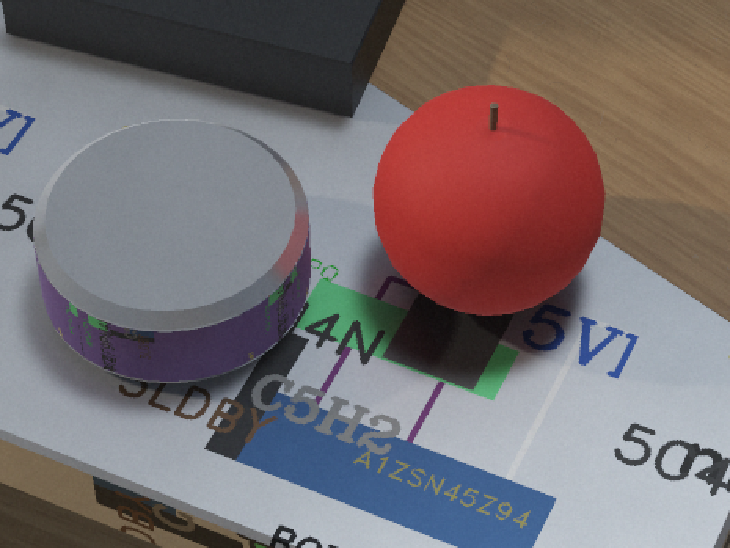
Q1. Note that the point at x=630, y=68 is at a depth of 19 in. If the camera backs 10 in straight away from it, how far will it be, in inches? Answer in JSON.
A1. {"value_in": 29}

